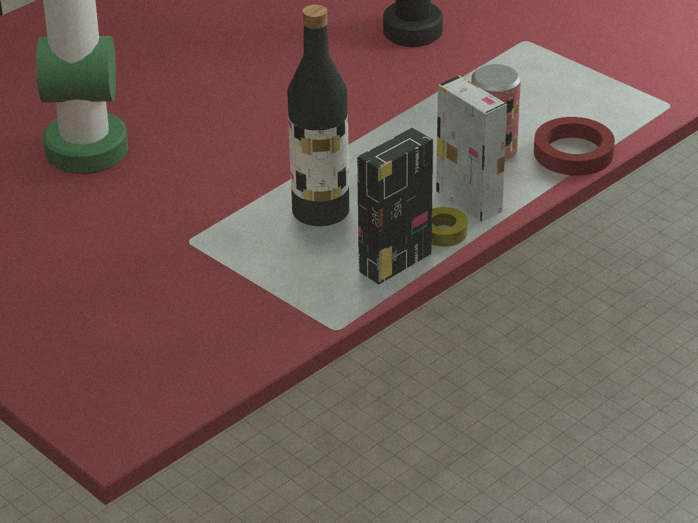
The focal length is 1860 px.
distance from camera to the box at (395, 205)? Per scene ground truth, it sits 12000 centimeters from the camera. That 12000 centimeters doesn't fit this picture. I'd estimate 228 centimeters.
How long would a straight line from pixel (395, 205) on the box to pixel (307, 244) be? 17 centimeters
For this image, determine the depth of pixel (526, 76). 272 centimeters
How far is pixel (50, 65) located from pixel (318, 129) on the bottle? 39 centimeters
